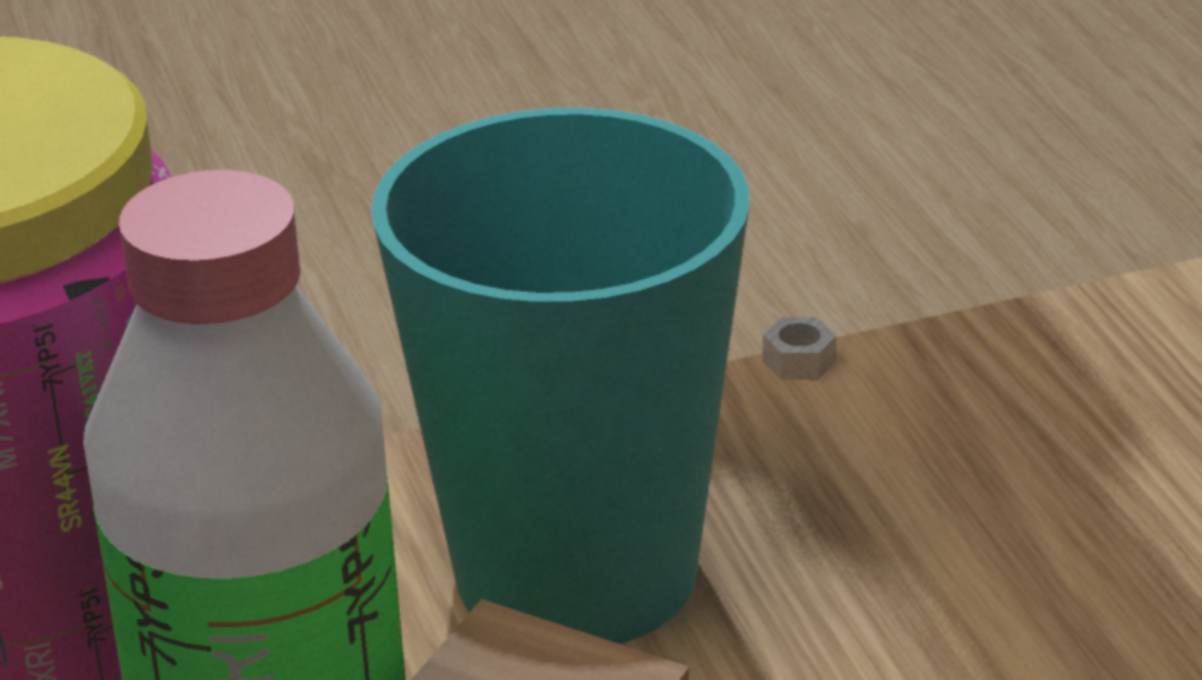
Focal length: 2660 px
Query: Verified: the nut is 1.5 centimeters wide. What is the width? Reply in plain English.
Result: 1.5 centimeters wide.
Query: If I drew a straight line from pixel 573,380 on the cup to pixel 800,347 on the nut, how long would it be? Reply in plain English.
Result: I get 11.9 centimeters.
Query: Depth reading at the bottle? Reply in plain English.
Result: The camera is 38.2 centimeters from the bottle.
